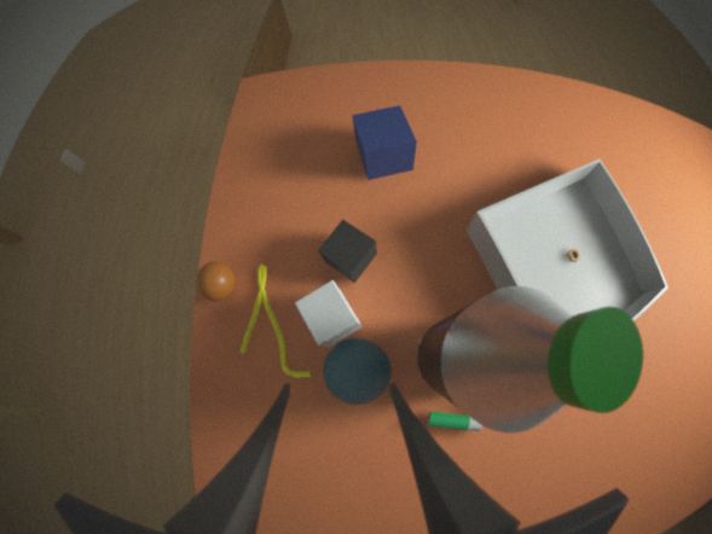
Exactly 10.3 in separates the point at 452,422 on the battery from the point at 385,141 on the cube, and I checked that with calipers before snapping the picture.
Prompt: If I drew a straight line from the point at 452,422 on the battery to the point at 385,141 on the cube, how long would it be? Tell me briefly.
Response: The stated value is 10.3 in.

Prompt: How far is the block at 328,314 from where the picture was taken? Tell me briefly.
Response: The camera is 9.4 in from the block at 328,314.

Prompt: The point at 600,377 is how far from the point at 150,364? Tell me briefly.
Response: It comes to 57.7 in.

